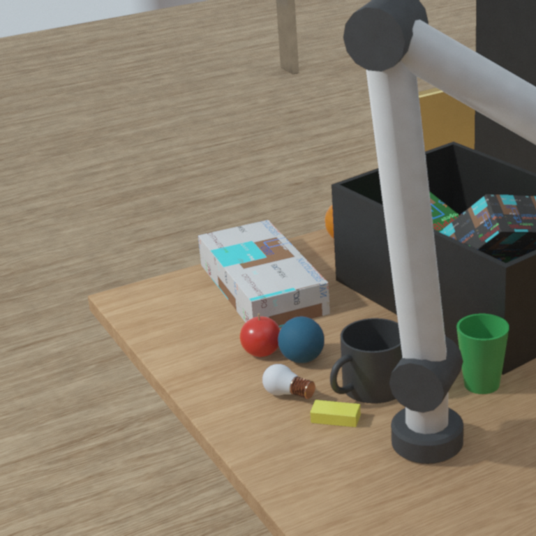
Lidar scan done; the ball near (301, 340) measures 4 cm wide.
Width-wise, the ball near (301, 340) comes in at 4 cm.
